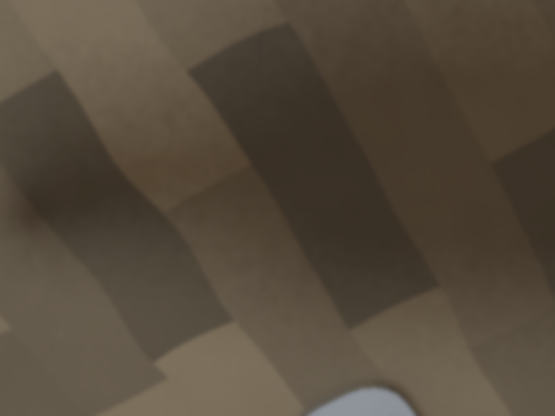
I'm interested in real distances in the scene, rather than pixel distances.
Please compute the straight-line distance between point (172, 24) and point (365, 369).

8.5cm.

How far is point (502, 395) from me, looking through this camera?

23.1cm.

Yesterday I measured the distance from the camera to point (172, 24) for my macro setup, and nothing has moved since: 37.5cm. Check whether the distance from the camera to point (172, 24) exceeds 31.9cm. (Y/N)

Y.

